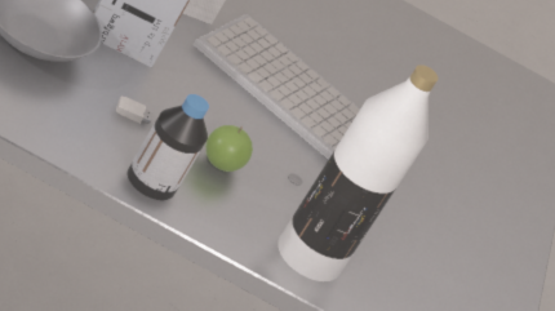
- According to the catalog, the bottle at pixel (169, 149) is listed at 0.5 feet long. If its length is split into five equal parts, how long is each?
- That comes to 0.1 feet.
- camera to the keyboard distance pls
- It's 12.1 feet away.
